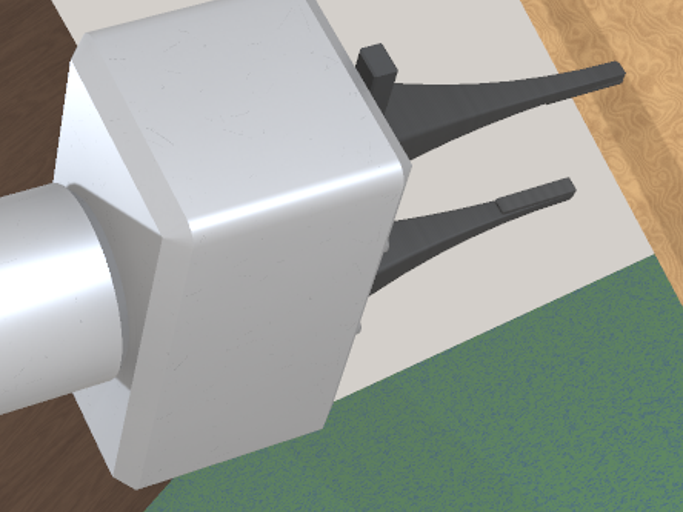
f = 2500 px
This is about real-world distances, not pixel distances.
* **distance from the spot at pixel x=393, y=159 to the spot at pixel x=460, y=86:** 2.1 inches
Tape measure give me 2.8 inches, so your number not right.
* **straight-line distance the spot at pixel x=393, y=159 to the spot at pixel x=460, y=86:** 2.8 inches
